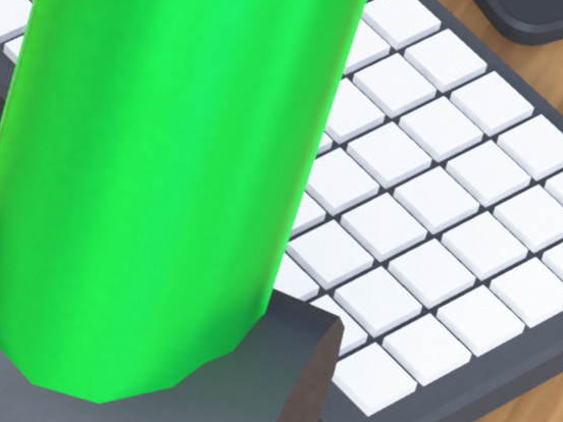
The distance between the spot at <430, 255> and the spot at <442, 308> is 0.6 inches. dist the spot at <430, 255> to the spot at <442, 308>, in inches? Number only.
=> 0.6
